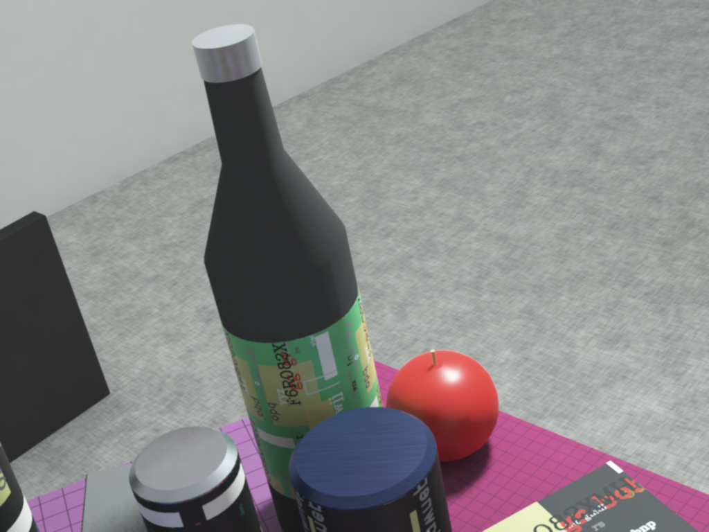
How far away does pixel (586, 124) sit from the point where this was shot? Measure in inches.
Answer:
approx. 119.5 in
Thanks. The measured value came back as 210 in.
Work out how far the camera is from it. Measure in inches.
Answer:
210 in
